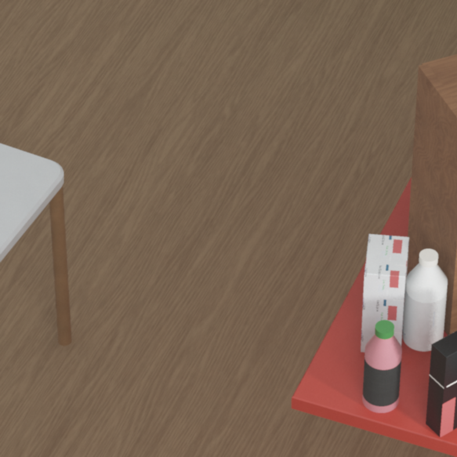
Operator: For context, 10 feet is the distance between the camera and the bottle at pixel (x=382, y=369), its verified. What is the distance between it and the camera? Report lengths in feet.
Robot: 10 feet
